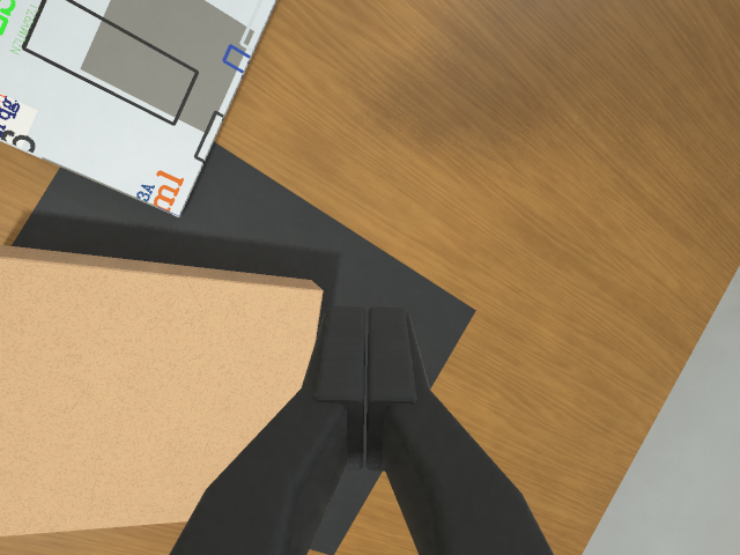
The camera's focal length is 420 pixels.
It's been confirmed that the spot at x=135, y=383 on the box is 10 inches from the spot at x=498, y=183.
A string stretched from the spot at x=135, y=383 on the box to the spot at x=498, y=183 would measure 10 inches.
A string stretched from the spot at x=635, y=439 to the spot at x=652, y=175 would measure 9.4 inches.
